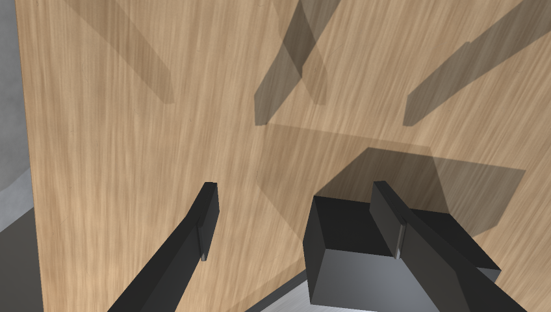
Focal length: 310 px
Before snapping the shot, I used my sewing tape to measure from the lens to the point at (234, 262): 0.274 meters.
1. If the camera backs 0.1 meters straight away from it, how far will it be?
0.374 meters
